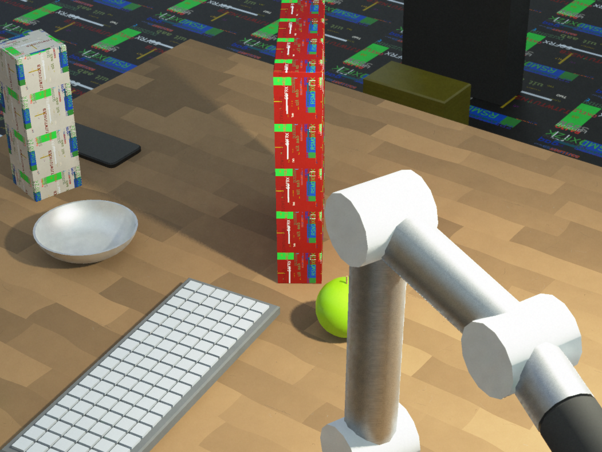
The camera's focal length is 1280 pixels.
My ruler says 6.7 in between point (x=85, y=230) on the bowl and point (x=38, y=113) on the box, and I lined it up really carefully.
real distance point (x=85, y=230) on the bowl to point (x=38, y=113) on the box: 6.7 in
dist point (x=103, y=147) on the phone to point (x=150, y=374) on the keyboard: 21.9 in
